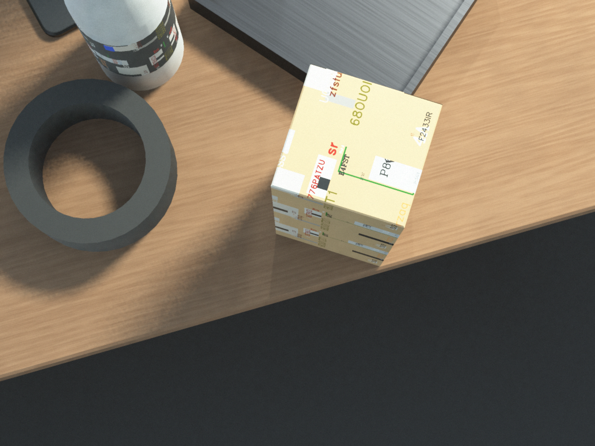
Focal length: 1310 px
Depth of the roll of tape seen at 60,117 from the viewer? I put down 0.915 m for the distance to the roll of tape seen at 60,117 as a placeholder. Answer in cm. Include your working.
Actual size ≈ 11.5 cm
Edges: (21, 111), (162, 217)
Apparent size = √((162 − 21)² + (217 − 111)²) = 176 px
Depth = focal length × actual size ÷ apparent size = 1310 × 11.5 ÷ 176 = 85.6 cm
